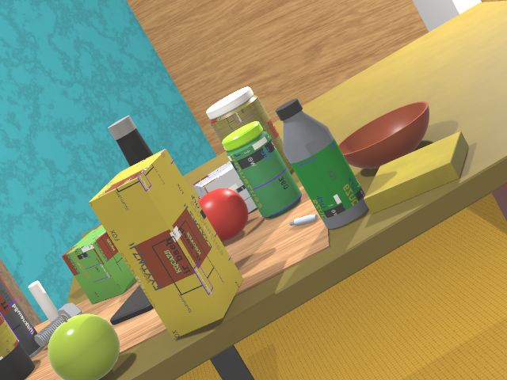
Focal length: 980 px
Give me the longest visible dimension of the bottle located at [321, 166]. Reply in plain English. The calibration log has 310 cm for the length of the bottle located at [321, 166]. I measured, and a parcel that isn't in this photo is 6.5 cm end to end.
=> It looks closer to 15.8 cm, so I'd double-check that 310 cm.
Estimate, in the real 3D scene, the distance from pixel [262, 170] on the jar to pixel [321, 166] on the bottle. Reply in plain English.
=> I get 20.2 cm.
